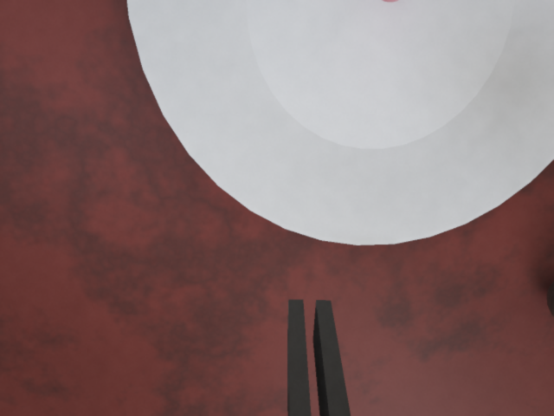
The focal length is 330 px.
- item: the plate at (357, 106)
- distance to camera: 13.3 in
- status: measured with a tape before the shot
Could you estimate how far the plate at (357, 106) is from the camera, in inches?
13.3 in.

